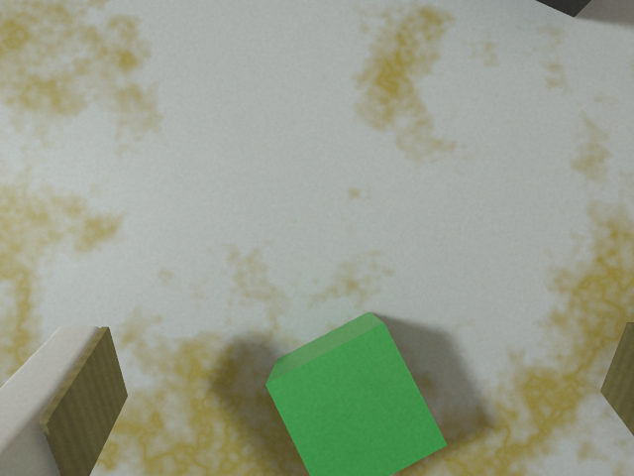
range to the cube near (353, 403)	0.089 m
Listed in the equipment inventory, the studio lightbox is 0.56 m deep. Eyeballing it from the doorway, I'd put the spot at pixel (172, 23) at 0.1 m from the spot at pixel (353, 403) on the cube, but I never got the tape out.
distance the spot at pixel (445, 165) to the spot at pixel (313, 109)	0.039 m
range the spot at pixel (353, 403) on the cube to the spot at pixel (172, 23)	0.11 m
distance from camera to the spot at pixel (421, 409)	0.089 m
